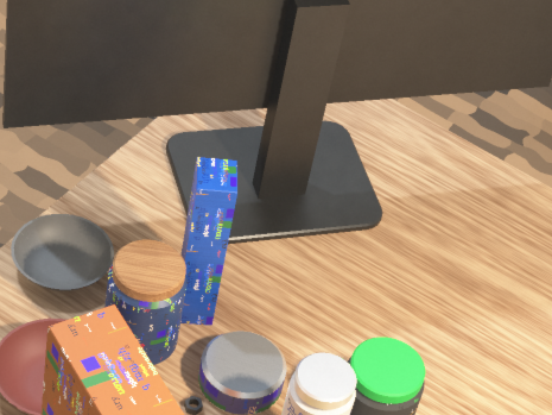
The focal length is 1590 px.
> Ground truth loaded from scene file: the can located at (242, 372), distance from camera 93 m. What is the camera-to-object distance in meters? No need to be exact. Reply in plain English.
I think there's been a mix-up: it looks like 1.6 m, not 93 m.
